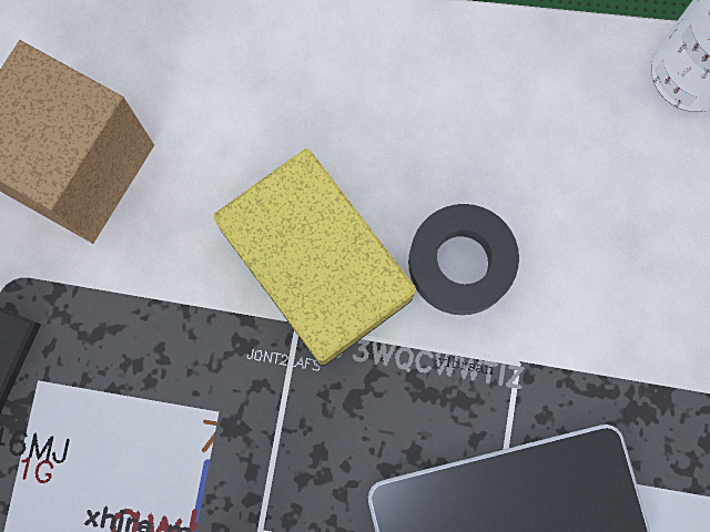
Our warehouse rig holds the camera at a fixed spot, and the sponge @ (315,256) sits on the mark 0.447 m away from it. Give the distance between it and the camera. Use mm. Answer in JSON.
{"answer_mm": 447}
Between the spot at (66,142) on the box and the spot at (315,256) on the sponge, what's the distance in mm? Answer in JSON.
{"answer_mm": 113}
